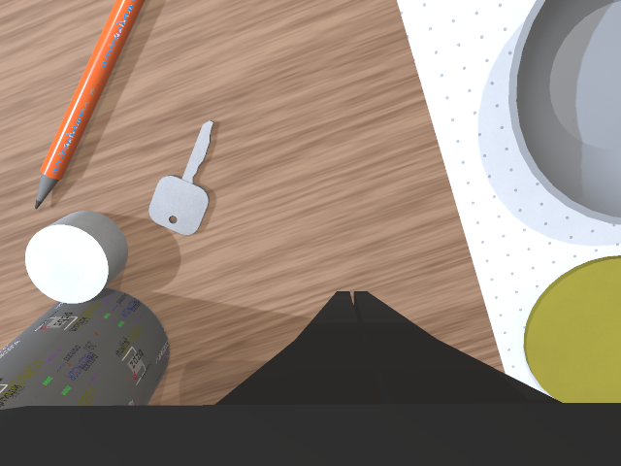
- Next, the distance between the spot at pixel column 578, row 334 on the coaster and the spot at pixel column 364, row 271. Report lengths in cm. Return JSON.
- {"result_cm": 11.2}
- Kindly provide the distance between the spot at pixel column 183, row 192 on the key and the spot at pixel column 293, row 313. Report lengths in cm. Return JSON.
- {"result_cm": 8.1}
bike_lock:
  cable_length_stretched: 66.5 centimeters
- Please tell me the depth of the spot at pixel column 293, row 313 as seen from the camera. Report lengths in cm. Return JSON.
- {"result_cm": 27.2}
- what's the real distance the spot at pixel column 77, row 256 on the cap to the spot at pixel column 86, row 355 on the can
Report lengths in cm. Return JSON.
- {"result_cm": 4.9}
